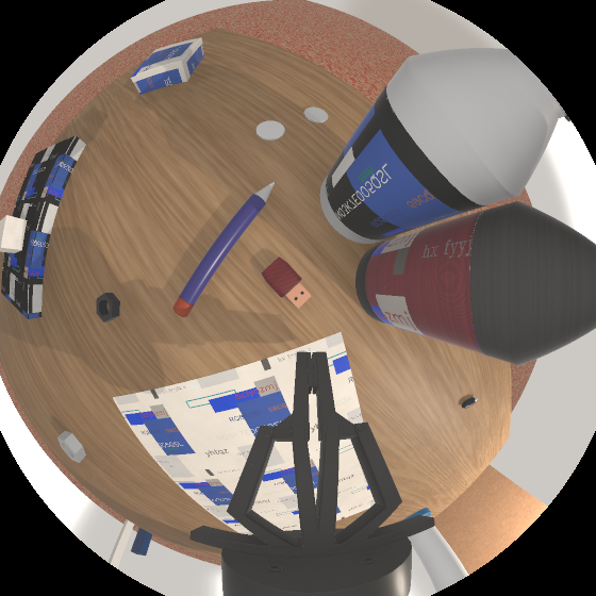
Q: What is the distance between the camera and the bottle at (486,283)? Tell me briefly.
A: Approximately 42 millimeters.
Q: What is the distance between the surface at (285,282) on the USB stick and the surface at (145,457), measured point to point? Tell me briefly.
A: About 227 millimeters, straight-line.
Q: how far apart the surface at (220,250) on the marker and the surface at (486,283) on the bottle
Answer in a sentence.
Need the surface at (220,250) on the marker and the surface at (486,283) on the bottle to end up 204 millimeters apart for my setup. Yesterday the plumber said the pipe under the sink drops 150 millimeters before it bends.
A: The distance is about 127 millimeters.
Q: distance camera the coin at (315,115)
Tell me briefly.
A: About 125 millimeters from the camera.
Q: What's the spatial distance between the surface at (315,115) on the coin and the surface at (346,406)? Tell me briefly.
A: Looks like 247 millimeters.
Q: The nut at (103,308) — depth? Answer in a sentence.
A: It's roughly 106 millimeters from the lens.
